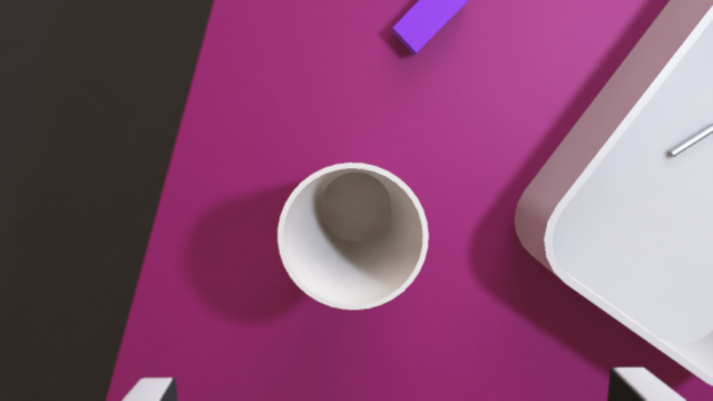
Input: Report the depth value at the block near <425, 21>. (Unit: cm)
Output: roughly 36 centimeters
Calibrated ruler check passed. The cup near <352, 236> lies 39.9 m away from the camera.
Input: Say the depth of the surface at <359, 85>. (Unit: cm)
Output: roughly 38.4 centimeters
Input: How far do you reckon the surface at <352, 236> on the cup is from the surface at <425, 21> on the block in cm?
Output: roughly 16.6 centimeters
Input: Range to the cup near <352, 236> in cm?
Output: That 39.9 m doesn't fit this picture. I'd estimate 39.9 centimeters.
